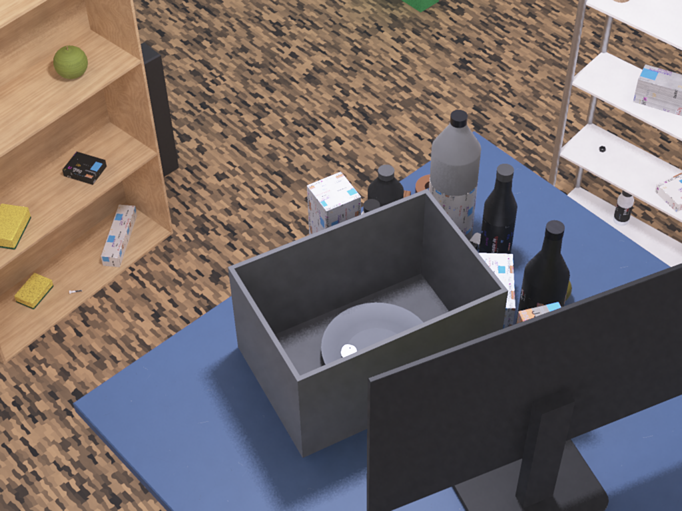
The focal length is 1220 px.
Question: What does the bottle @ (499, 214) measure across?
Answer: 0.06m.

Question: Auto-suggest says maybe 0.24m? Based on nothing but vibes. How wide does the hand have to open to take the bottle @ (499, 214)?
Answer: 0.06m.

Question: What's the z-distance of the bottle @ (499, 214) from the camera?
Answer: 2.18m.

